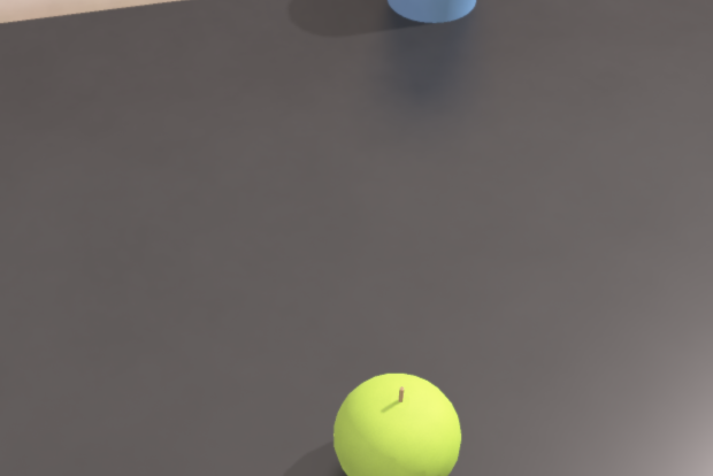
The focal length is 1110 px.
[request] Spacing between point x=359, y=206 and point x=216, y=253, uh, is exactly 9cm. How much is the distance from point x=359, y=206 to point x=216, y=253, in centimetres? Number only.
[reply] 9
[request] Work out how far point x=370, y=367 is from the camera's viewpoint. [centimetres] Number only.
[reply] 56.4
